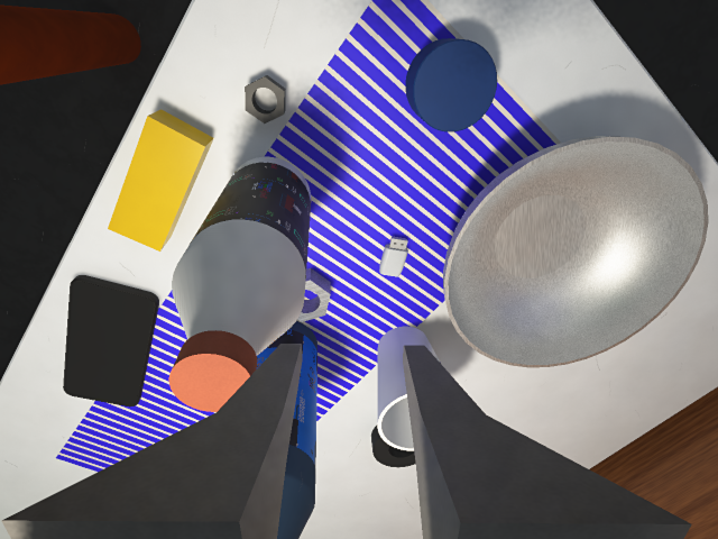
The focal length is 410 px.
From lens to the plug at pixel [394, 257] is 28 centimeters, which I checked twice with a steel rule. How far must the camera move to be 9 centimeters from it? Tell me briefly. It works out to 19 centimeters.
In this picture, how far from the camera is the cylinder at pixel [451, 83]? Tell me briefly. Depth: 21.1 centimeters.
